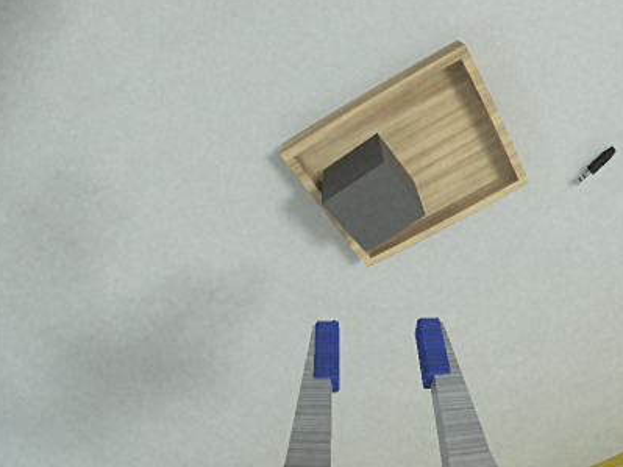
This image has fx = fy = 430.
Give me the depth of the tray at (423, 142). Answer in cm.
~24 cm
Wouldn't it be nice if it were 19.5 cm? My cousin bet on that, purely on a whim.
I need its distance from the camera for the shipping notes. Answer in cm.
~24 cm
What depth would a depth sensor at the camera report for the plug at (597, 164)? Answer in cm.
~23.7 cm
